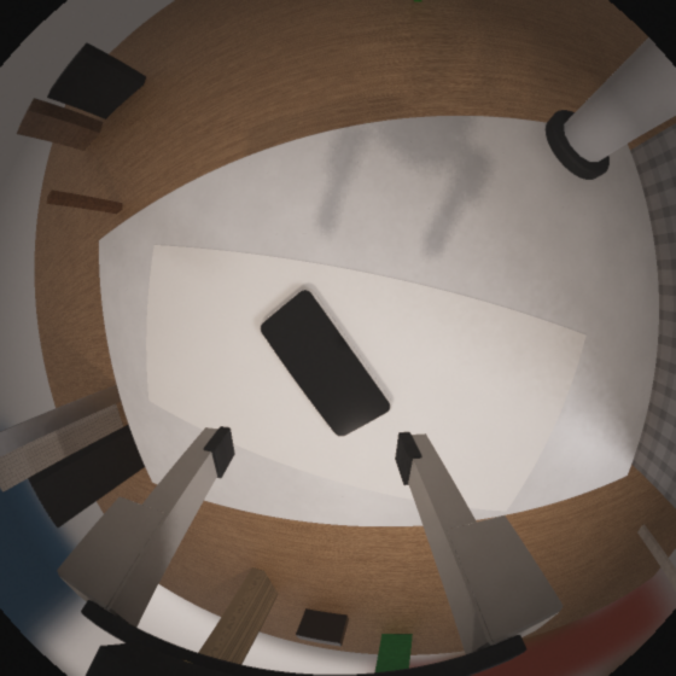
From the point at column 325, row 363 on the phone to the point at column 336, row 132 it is 0.255 meters.
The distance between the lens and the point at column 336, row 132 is 0.236 meters.
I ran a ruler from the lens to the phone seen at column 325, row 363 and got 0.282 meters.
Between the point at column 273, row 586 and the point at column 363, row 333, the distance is 2.831 meters.
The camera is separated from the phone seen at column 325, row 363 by 0.282 meters.
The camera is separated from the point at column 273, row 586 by 1.724 meters.
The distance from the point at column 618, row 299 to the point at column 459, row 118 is 0.288 meters.
